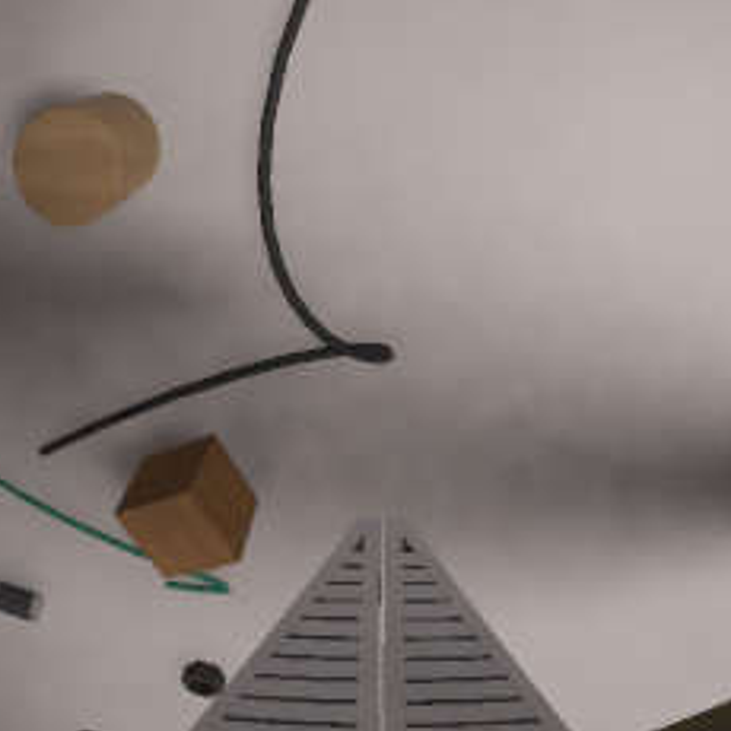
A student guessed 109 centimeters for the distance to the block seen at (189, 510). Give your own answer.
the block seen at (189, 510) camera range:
27.4 centimeters.
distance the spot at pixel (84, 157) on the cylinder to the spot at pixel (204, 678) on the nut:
33.9 centimeters.
